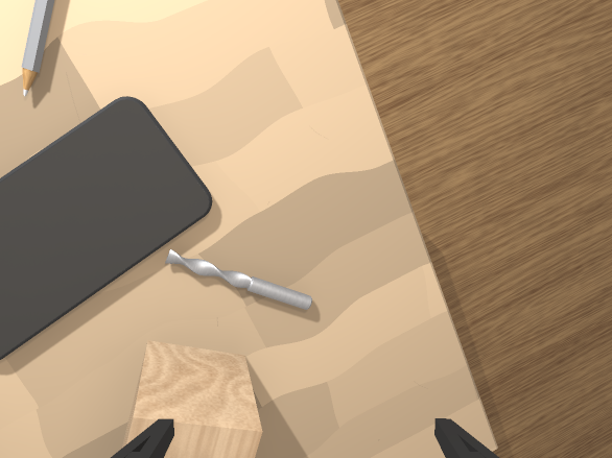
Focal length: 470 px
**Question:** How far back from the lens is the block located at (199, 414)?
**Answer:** About 22.4 centimeters

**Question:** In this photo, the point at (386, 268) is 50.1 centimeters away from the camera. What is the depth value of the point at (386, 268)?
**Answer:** 50.1 centimeters

